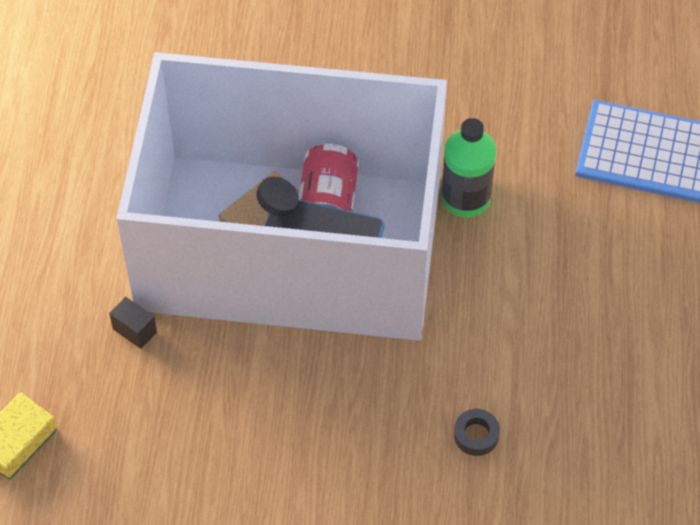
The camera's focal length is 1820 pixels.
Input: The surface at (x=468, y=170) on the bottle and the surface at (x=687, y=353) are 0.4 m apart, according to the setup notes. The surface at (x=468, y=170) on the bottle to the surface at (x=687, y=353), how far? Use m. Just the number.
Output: 0.4
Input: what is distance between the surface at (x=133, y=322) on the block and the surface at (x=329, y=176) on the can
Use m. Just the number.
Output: 0.3
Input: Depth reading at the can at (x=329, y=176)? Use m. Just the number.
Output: 2.6
